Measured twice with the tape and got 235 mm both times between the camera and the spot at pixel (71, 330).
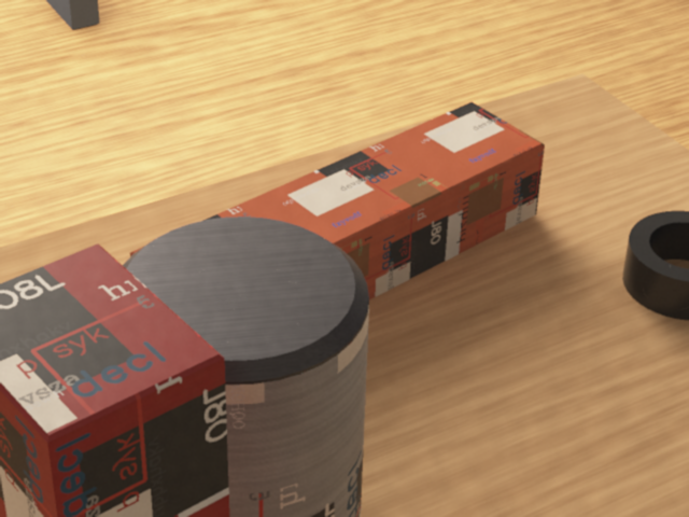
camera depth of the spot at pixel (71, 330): 235 mm
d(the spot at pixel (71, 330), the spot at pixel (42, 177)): 1517 mm
